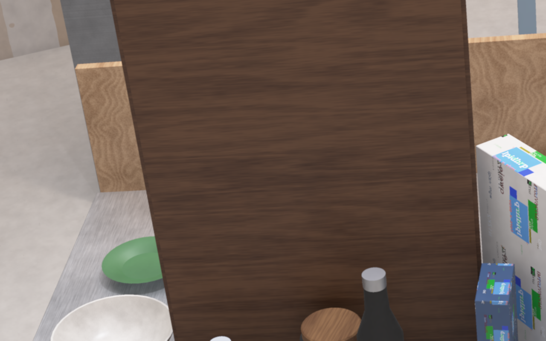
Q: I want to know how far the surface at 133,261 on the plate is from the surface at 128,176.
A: 31 centimeters
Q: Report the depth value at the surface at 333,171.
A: 183 centimeters
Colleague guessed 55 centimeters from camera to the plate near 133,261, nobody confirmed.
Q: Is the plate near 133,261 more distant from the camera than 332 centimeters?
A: no
